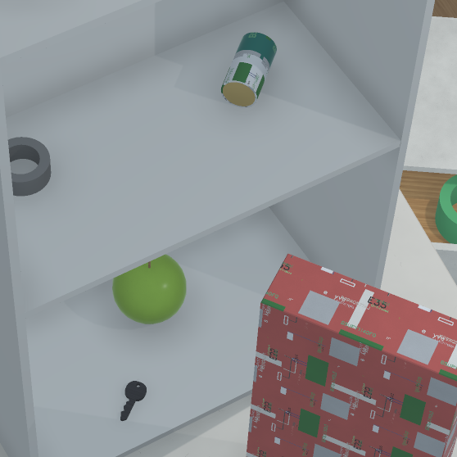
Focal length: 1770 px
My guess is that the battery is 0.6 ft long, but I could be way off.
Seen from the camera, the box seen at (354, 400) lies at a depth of 4.8 ft.
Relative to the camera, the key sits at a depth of 5.7 ft.
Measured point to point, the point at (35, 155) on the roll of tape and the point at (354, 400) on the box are 1.1 ft apart.
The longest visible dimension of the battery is 0.2 ft.
